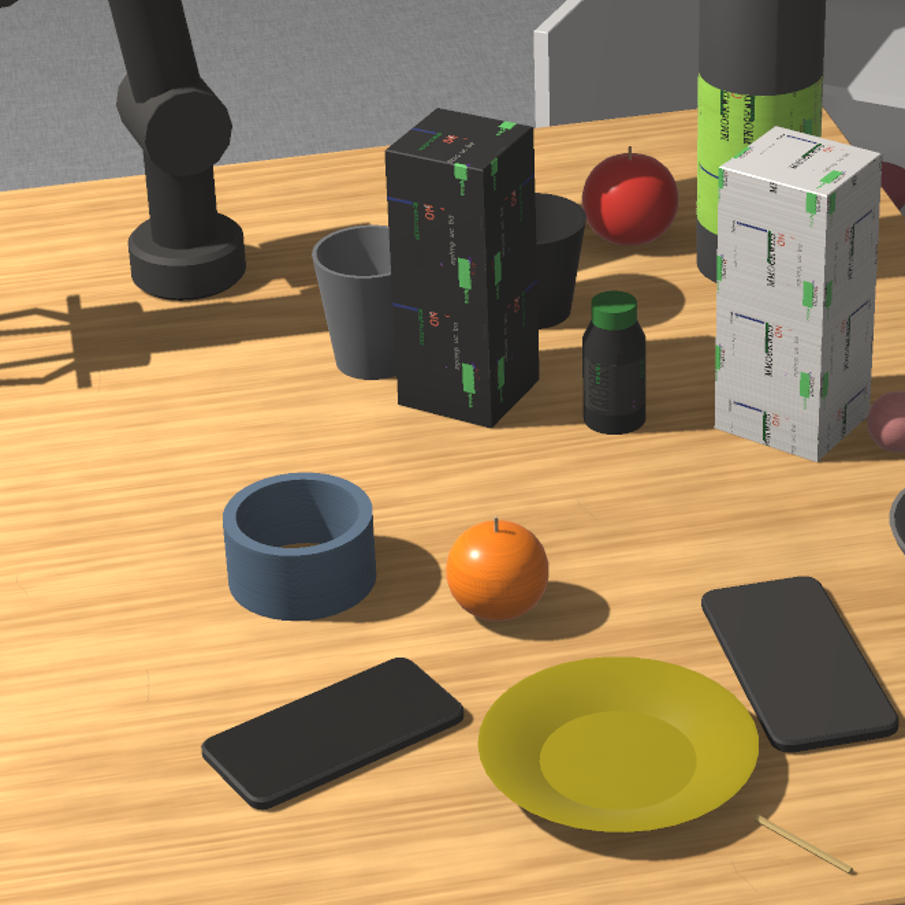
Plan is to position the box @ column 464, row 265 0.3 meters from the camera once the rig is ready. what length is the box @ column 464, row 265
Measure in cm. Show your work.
Depth ≈ 183.3 cm
Edges: (458, 112), (465, 421)
Size in the image = √((465 - 458)² + (421 - 112)²) = 309 px
Focal length ≈ 2750 px
True size = depth · size in the image / focal length = 183.3 · 309 / 2750 = 20.6 cm
